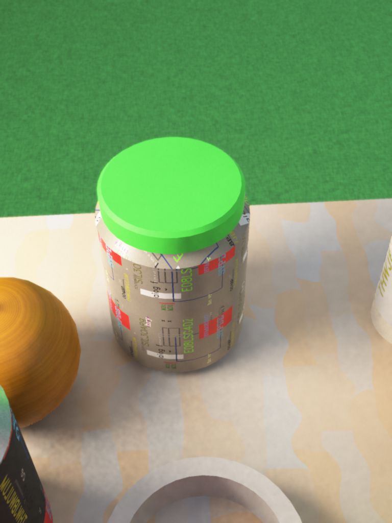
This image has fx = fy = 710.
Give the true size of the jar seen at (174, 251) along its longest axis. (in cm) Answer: around 13.2 cm
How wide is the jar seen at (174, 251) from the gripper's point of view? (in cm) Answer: around 7.6 cm
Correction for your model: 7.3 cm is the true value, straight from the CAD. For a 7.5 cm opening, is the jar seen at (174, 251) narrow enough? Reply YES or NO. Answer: YES
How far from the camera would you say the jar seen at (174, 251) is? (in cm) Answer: around 32.3 cm
